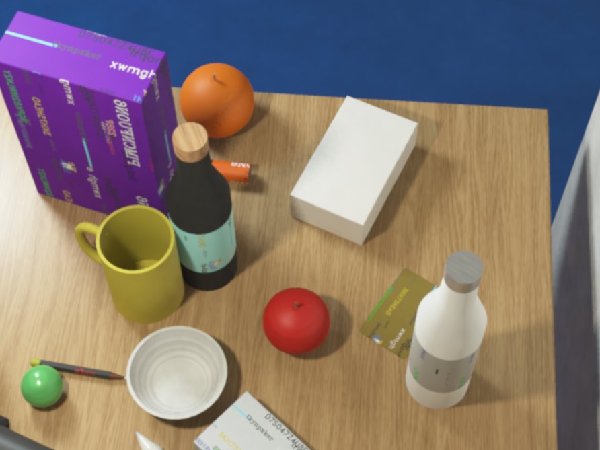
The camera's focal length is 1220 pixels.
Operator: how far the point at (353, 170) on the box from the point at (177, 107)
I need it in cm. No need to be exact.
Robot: 22
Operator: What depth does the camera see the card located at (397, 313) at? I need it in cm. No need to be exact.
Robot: 121
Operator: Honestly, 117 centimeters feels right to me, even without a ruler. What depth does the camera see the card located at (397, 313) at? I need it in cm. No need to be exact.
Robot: 121
